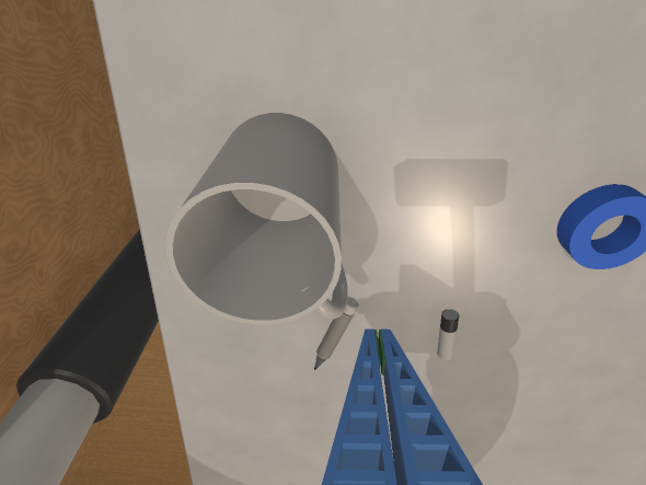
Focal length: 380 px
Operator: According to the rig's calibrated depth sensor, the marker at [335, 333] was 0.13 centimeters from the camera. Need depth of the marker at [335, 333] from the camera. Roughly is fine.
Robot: About 33 centimeters, going by the photo. Is 0.13 centimeters a typo?
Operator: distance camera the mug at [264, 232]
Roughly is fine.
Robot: The depth is 27 centimeters.
